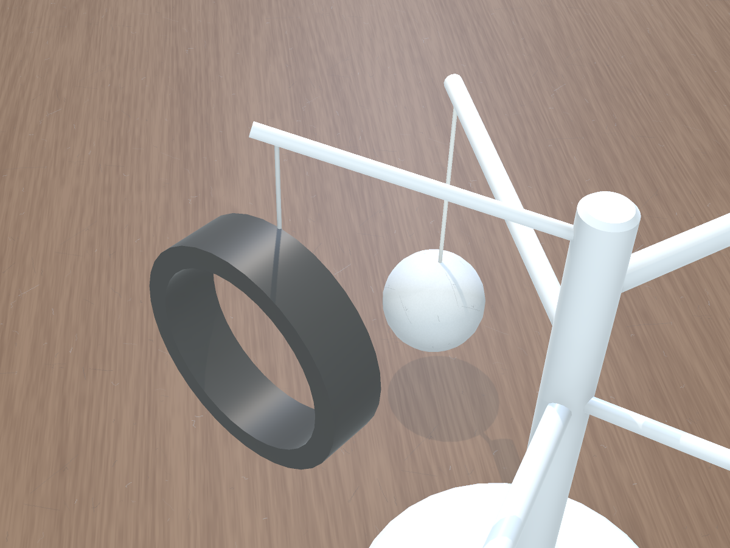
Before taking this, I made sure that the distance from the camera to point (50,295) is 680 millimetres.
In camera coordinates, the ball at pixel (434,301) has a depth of 565 millimetres.
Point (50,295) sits 680 millimetres from the camera.
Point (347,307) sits 355 millimetres from the camera.
